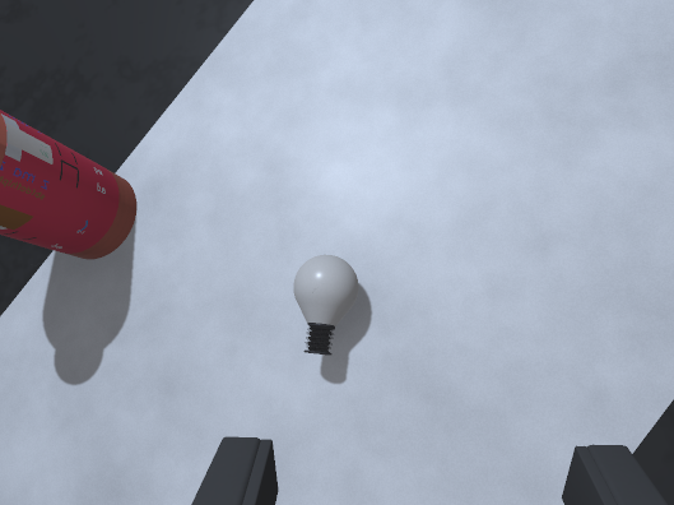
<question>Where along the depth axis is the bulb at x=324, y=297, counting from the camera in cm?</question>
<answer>about 21 cm</answer>
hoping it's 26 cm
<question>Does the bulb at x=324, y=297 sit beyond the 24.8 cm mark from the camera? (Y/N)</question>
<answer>N</answer>
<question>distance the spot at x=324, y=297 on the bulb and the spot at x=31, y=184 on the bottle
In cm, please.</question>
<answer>about 15.1 cm</answer>
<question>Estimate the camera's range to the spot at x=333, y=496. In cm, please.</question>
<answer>about 21.5 cm</answer>
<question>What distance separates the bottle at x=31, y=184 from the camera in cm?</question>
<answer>about 22.7 cm</answer>
